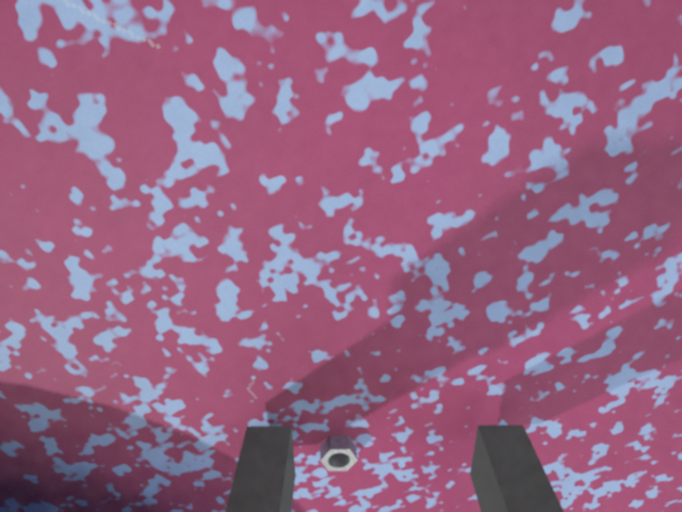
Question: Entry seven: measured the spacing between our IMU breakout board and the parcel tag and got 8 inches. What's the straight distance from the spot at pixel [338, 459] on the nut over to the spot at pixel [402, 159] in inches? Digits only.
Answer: 3.7

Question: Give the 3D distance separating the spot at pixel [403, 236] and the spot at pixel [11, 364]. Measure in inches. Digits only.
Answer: 4.1

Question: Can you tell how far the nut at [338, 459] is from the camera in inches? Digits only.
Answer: 5.3

